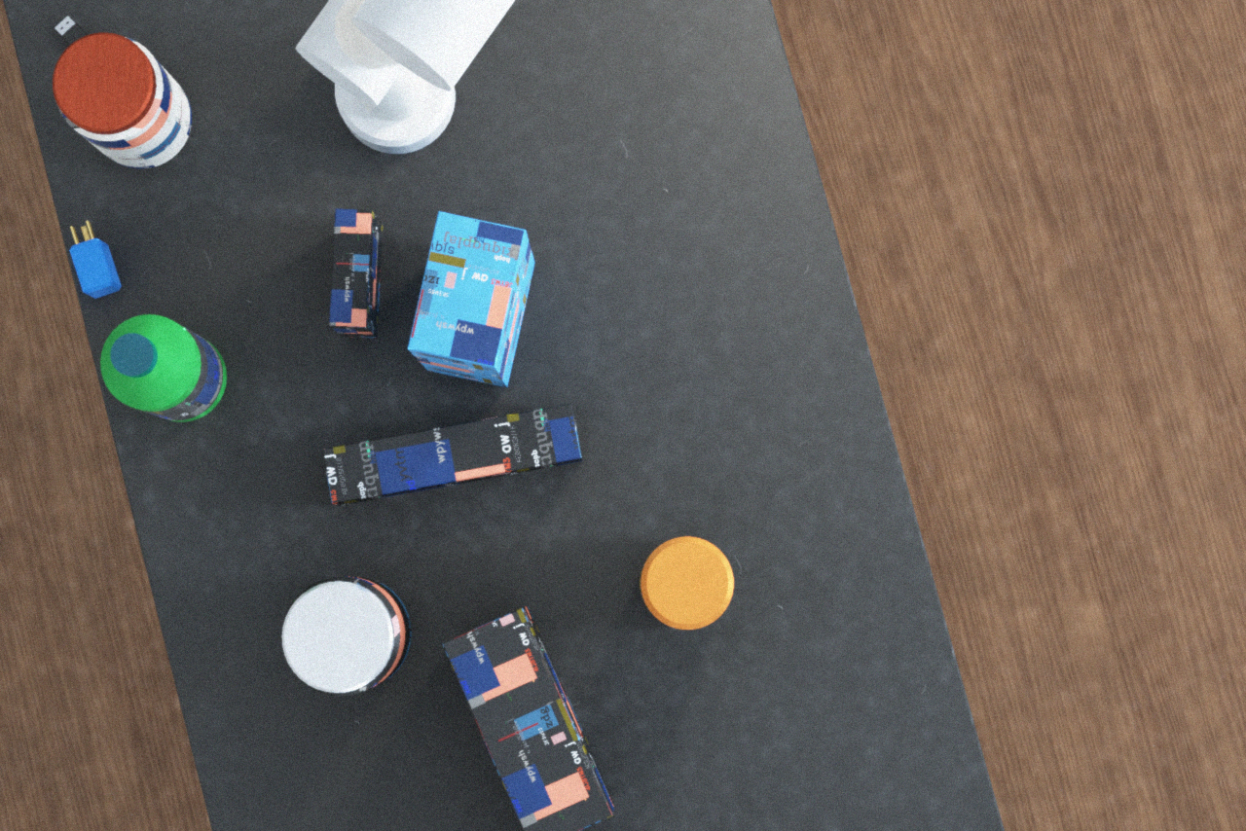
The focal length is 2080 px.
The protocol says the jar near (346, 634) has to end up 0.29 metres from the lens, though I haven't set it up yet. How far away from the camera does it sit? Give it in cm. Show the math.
Physical size: about 9.5 cm
Opposite edges: (281, 636), (410, 636)
Size in the image = 410 - 281 = 129 px
Depth = focal length * physical size / size in the image = 2080 * 9.5 / 129 = 153.2 cm
